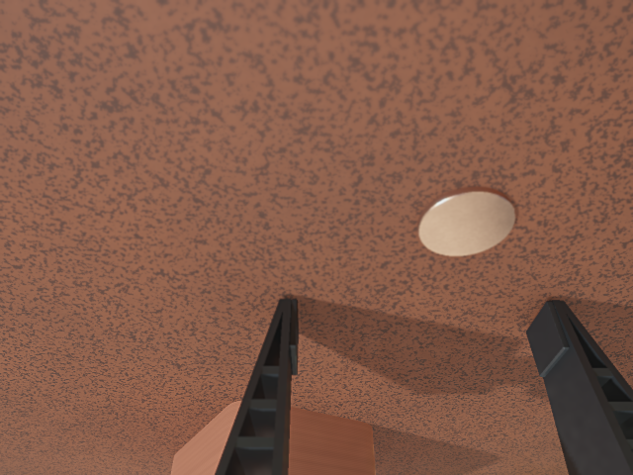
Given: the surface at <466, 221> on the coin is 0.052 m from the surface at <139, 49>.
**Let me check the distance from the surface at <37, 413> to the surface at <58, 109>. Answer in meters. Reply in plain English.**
From the surface at <37, 413> to the surface at <58, 109> it is 0.115 m.

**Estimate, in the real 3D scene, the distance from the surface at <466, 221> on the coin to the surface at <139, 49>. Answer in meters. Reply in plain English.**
A string stretched from the surface at <466, 221> on the coin to the surface at <139, 49> would measure 0.052 m.

